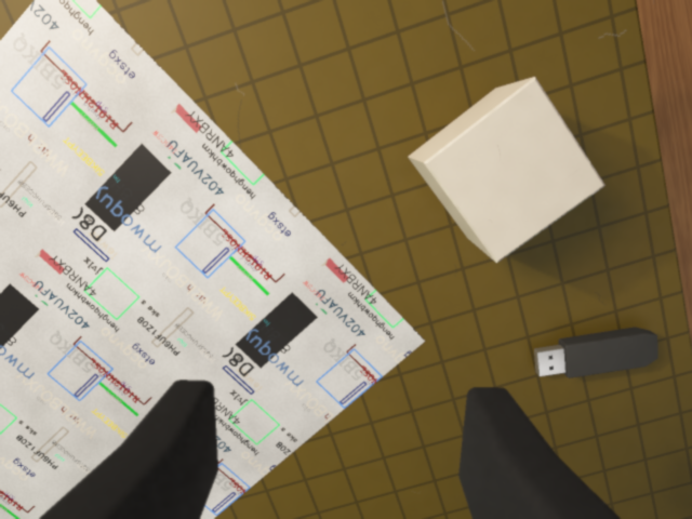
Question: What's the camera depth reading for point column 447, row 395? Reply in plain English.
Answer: It's about 23.3 centimeters away.

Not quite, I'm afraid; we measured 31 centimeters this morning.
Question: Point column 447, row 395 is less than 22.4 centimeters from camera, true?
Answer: no

